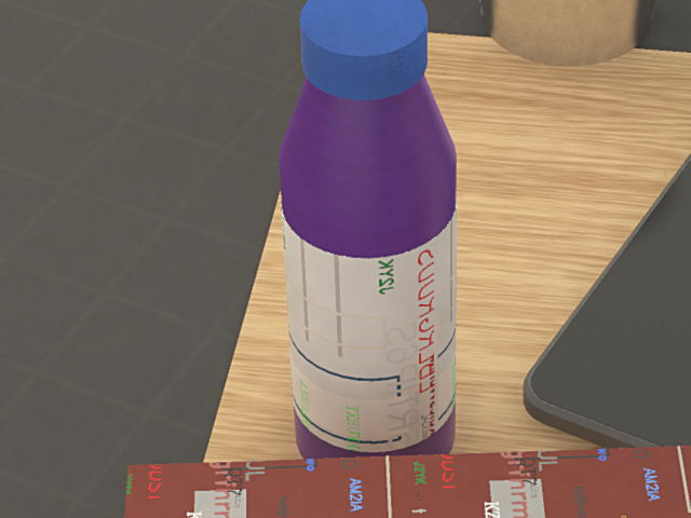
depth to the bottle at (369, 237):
594 millimeters
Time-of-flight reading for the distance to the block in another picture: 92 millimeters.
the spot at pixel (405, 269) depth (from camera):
603 millimeters
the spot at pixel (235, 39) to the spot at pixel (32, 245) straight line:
115 millimeters
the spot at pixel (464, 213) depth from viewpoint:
737 millimeters
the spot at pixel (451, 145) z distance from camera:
602 millimeters
